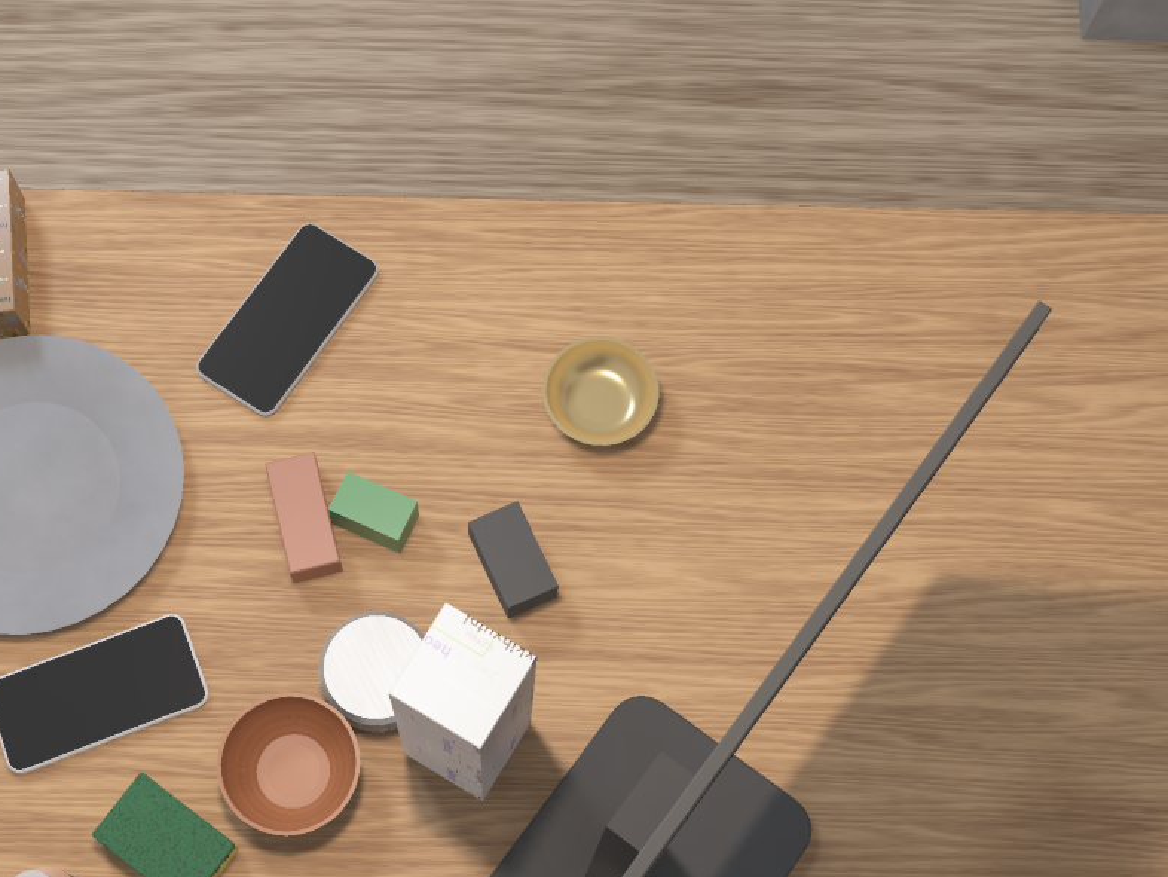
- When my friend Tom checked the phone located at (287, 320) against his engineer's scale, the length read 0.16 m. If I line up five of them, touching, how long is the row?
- It works out to 0.8 m.
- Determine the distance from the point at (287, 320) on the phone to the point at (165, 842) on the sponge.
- Straight line: 0.43 m.
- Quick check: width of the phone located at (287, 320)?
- 0.08 m
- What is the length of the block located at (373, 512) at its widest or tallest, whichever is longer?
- 0.06 m.
